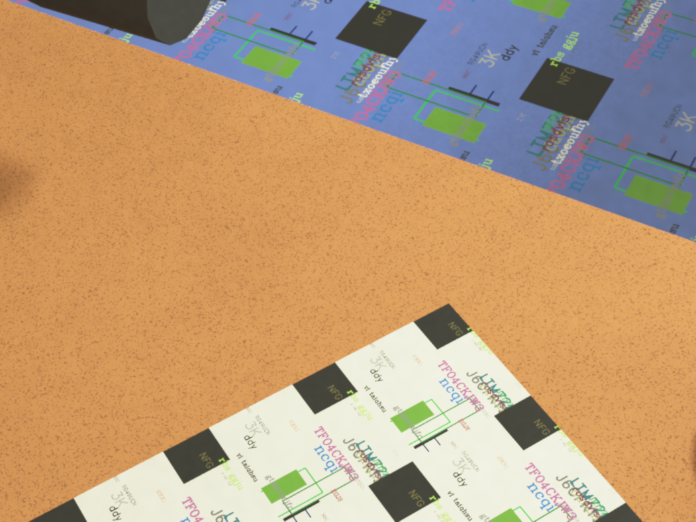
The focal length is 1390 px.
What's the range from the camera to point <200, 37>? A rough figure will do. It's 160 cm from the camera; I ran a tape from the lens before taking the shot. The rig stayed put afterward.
160 cm
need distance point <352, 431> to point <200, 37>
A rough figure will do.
about 109 cm
